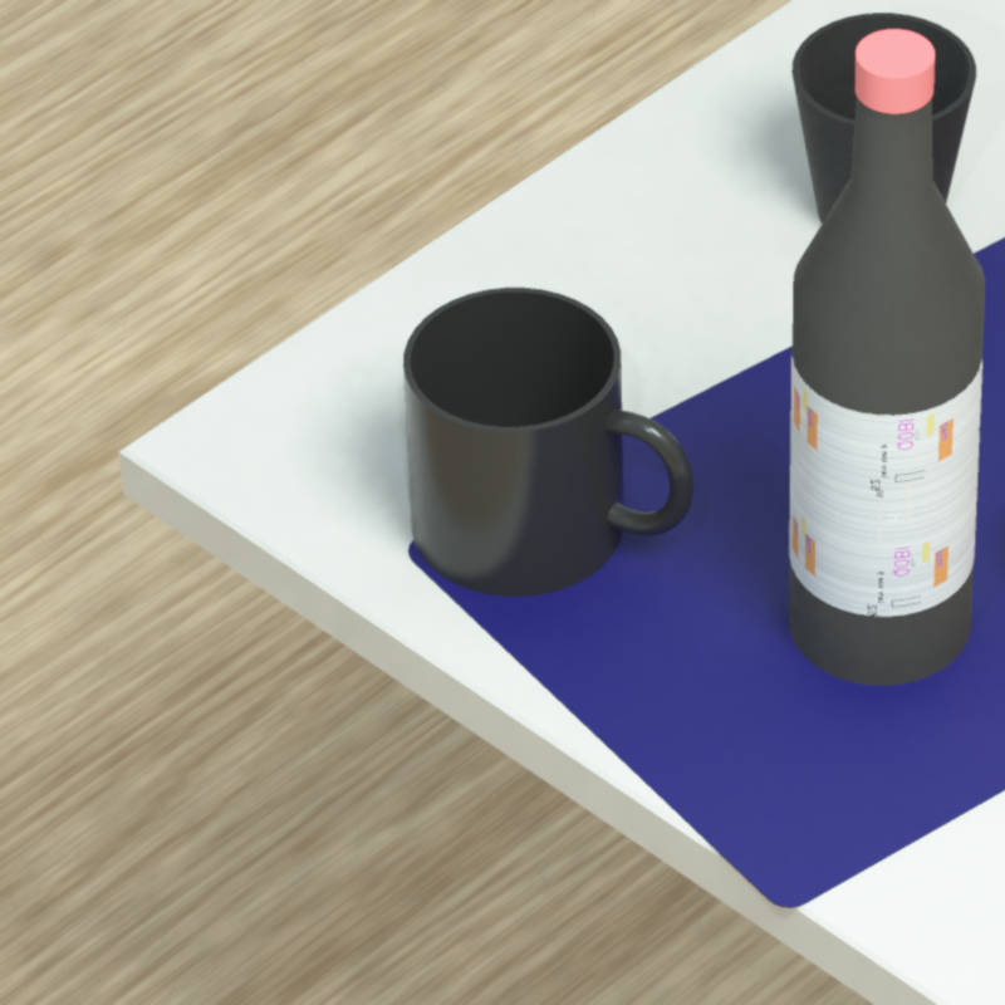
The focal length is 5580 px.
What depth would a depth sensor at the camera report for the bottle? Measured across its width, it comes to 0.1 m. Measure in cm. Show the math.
Real span = 10.0 cm (from the question)
Endpoints: (791, 355), (981, 359)
Span in pixels = sqrt((981 - 791)**2 + (359 - 355)**2) = 190 px
Depth = focal length * real span / span in pixels = 5580 * 10.0 / 190 = 293.7 cm
